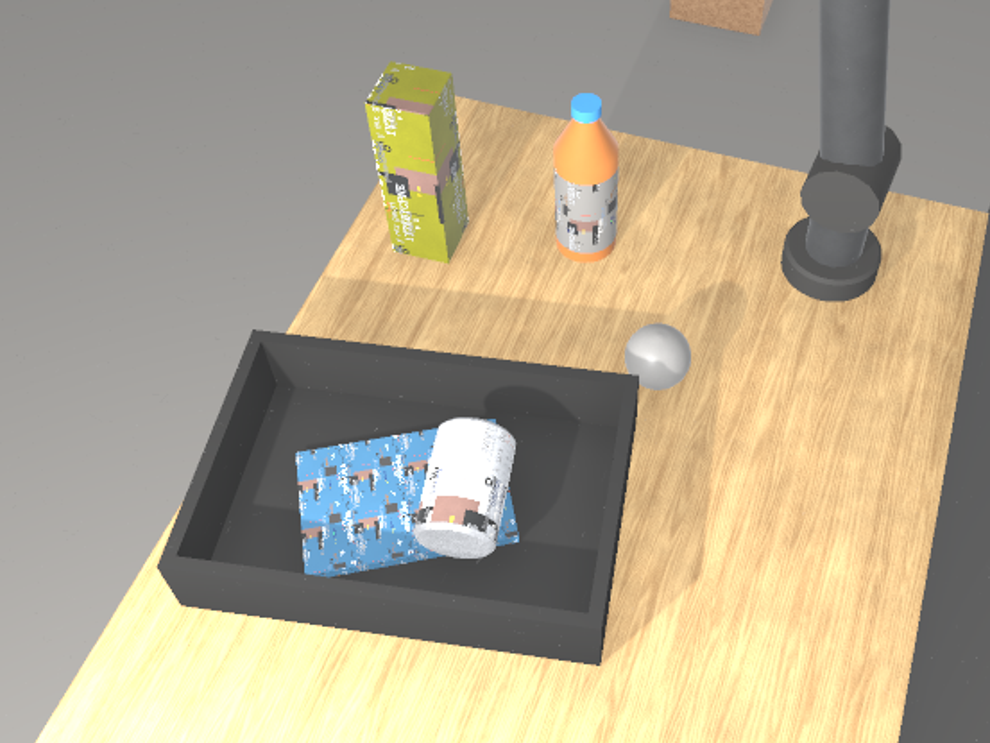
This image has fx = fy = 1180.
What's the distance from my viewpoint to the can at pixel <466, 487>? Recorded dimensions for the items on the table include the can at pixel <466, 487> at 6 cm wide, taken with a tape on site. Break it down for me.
True size ≈ 6.0 cm (from the question)
Opposite edges: (427, 480), (506, 495)
Size in the image = √((506 − 427)² + (495 − 480)²) = 80 px
Depth = focal length × true size / size in the image = 1180 × 6.0 / 80 = 88.5 cm
